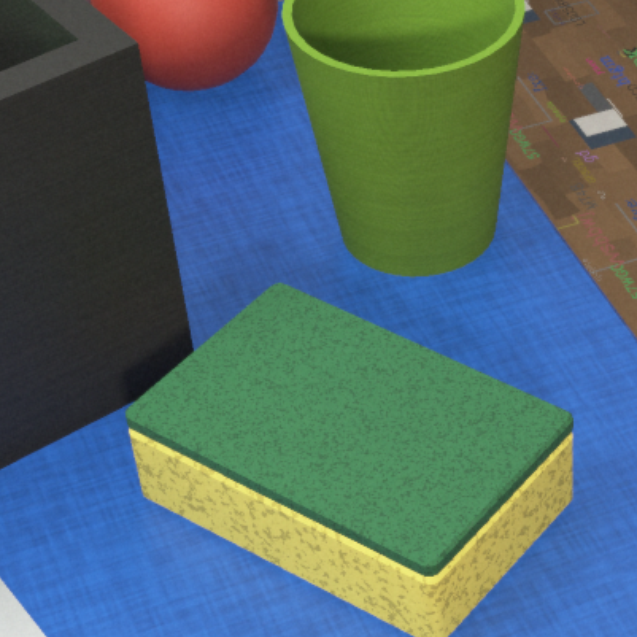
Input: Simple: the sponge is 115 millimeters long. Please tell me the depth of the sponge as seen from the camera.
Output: about 557 millimeters
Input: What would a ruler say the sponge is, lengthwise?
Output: 115 millimeters
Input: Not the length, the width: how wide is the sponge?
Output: about 78 millimeters
